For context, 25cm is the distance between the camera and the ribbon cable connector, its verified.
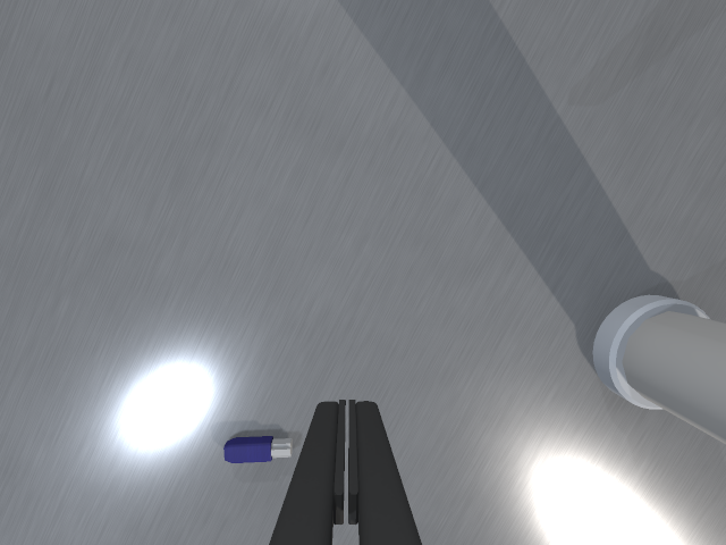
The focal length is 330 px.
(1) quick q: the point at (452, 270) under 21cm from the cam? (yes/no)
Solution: no
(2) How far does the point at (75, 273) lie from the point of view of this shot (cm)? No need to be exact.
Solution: 25cm
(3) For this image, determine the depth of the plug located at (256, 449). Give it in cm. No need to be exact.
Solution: 26cm
